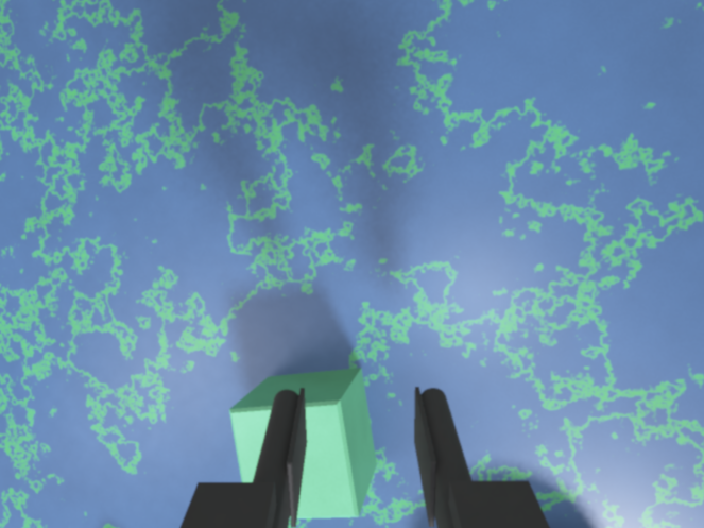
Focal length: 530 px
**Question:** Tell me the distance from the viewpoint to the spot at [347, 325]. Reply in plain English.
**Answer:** It's roughly 249 millimetres from the lens.

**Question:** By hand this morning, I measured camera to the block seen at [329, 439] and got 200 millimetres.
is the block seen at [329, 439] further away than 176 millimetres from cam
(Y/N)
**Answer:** Y

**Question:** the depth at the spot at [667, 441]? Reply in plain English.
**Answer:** Depth: 219 millimetres.

